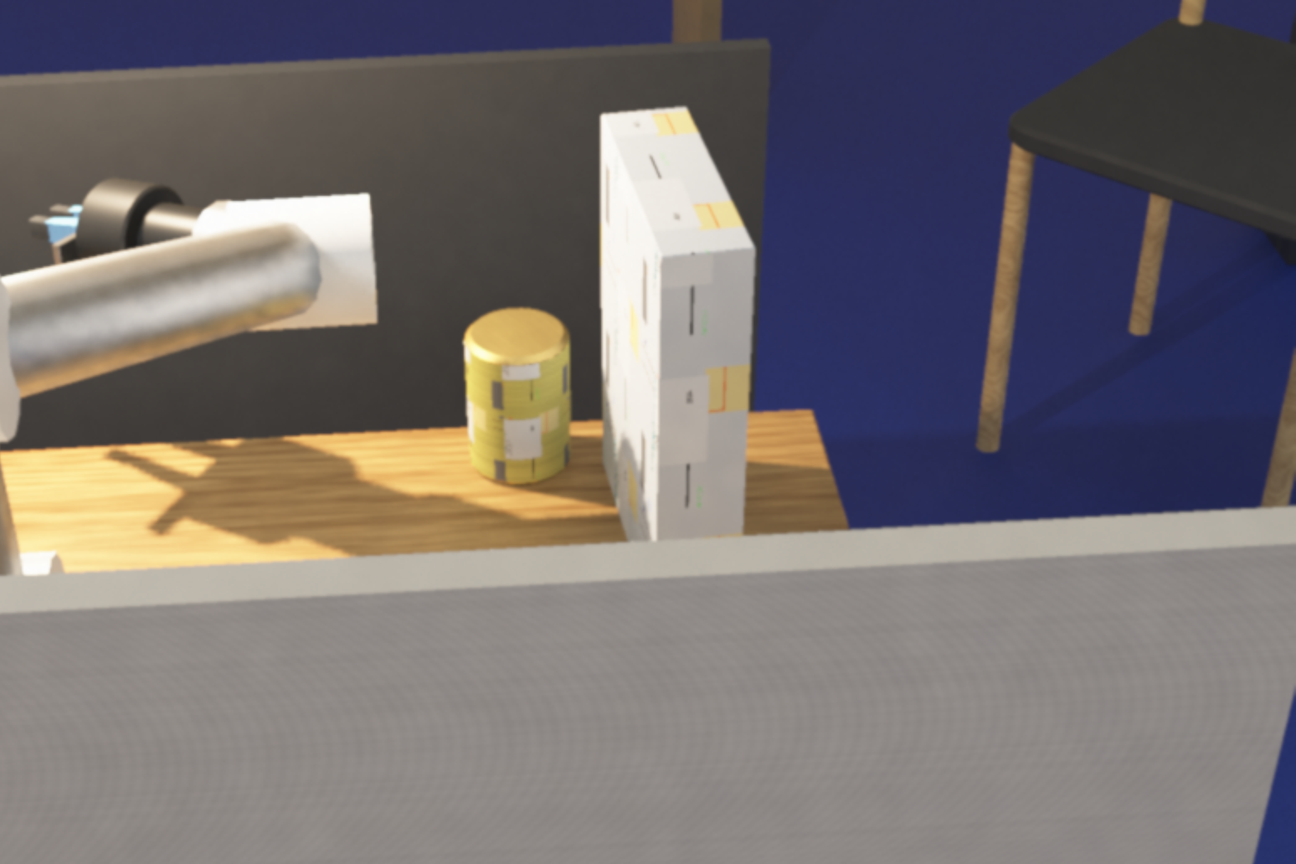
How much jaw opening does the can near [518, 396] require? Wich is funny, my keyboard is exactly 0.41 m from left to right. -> 0.07 m
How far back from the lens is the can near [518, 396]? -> 1.5 m
